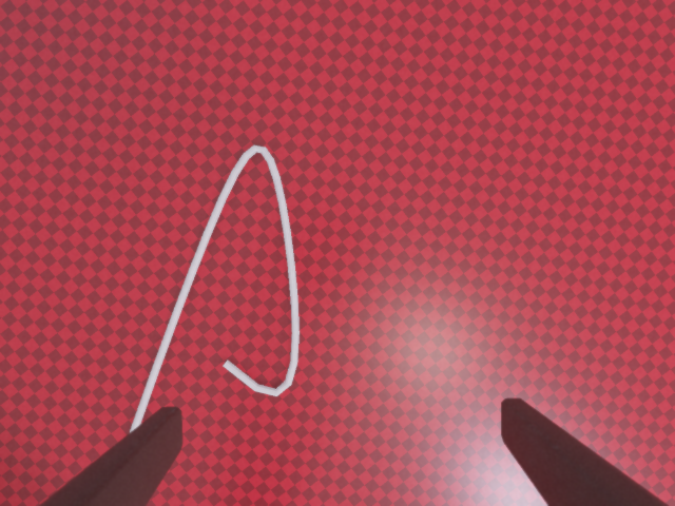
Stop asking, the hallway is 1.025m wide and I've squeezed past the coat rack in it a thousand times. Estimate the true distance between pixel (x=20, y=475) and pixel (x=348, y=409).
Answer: About 0.251m.
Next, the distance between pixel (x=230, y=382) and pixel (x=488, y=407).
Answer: About 0.198m.
